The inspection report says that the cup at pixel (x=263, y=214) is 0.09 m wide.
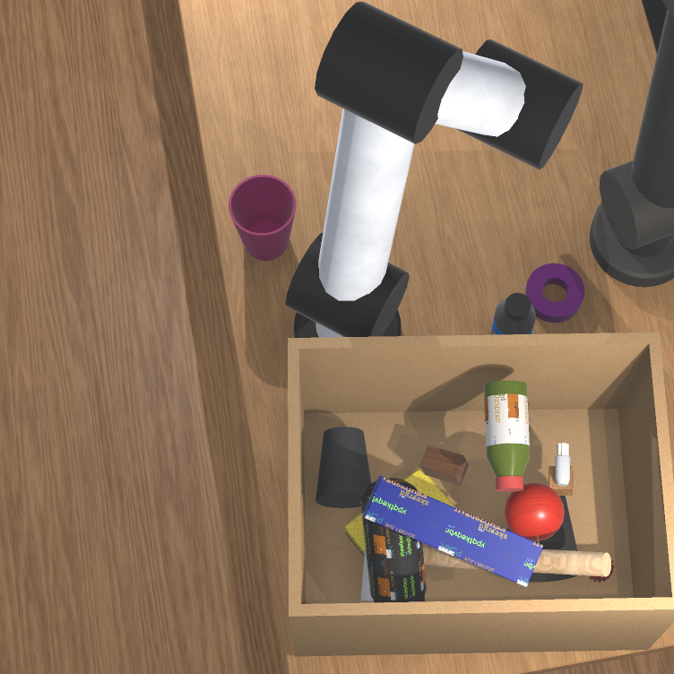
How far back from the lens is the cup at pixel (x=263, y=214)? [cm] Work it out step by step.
Physical size = 9.0 cm (as stated)
Opposite edges: (231, 217), (293, 217)
Apparent size = 293 - 231 = 62 px
Focal length ≈ 1640 px
Distance from the camera = focal length × physical size / apparent size = 1640 × 9.0 / 62 = 238.1 cm
